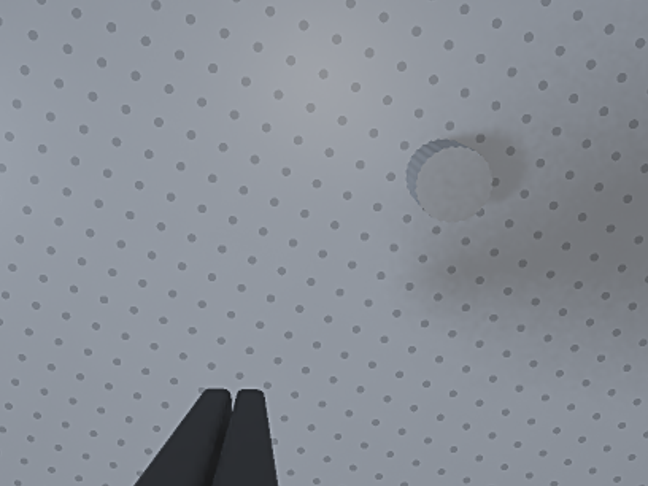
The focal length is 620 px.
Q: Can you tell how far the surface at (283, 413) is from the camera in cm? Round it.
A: That's 18 centimeters.
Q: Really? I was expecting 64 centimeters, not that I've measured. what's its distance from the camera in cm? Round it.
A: I'd say 18 centimeters.
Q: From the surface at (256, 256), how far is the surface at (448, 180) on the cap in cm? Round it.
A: My estimate is 5 centimeters.
